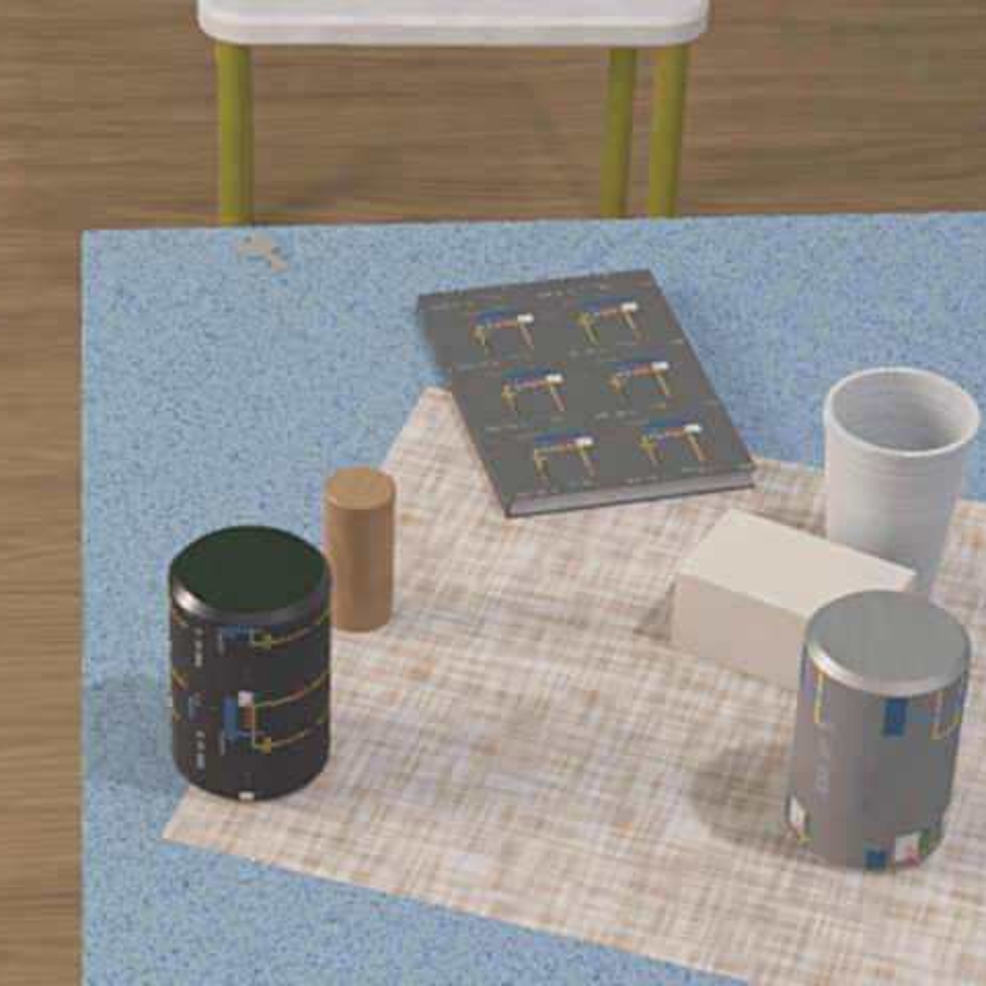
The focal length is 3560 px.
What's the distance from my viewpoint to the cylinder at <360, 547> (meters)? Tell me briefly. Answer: The depth is 1.71 m.
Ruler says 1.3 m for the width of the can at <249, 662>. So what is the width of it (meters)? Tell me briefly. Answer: It looks closer to 0.07 m, so I'd double-check that 1.3 m.
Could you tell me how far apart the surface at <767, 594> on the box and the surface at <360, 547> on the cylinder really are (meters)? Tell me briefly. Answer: Approximately 0.2 m.
